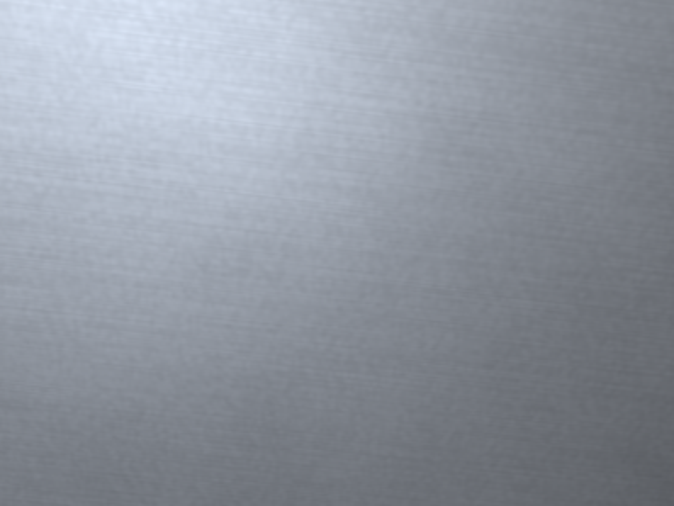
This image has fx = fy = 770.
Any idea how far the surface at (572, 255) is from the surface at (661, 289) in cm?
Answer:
0.9 cm
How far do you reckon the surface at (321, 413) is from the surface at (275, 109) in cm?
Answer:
3 cm
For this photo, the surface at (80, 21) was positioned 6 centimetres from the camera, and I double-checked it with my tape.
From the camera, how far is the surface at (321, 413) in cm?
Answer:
7.1 cm
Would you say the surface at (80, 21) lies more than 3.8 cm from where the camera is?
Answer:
yes
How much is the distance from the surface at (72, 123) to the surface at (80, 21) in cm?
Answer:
0.8 cm
